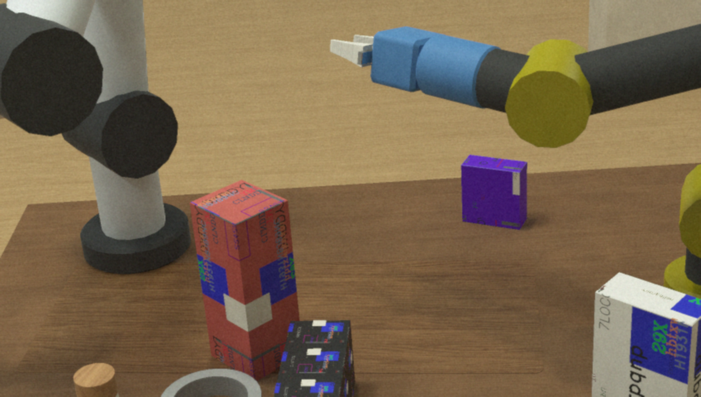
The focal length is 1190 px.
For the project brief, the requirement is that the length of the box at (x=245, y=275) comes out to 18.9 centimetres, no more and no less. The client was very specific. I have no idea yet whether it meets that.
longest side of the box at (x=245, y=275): 20.6 centimetres
